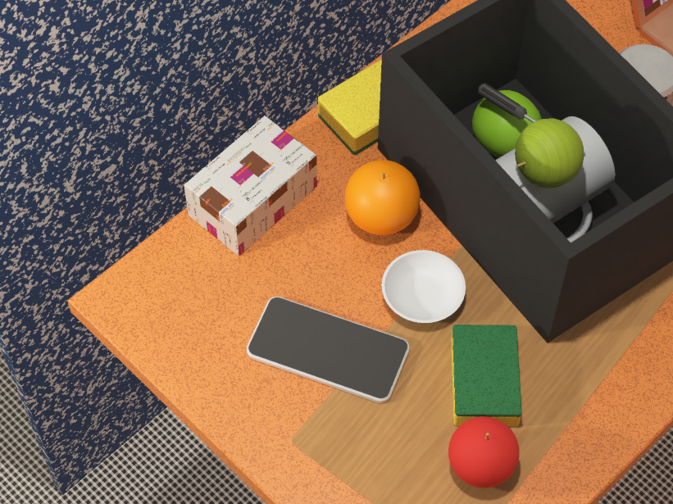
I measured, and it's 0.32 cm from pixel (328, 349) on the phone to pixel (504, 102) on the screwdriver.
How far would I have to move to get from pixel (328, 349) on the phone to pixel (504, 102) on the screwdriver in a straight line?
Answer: That 0.32 cm doesn't fit this picture. I'd estimate 0.32 meters.
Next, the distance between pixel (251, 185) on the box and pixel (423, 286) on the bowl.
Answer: about 0.21 meters
